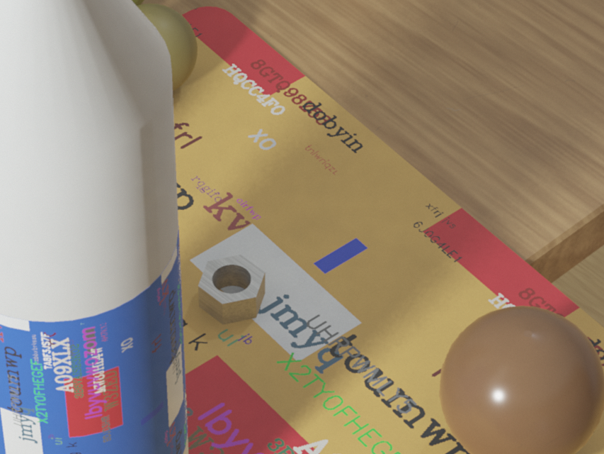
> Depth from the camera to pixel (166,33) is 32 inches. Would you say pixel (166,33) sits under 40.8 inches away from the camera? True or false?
true
